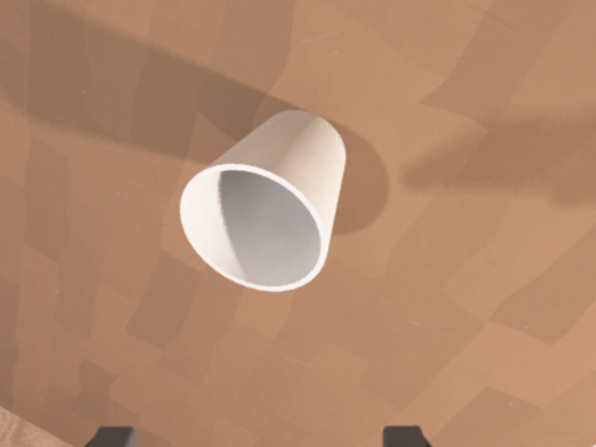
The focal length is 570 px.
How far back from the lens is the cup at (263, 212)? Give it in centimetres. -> Approximately 34.5 centimetres.
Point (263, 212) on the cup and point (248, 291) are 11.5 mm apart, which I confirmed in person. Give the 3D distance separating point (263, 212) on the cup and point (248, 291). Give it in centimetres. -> Roughly 11.5 centimetres. The 11.5 mm figure must have the wrong number or unit.
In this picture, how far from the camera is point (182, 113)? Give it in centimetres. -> Approximately 36.1 centimetres.
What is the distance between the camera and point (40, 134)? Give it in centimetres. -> Approximately 41.2 centimetres.
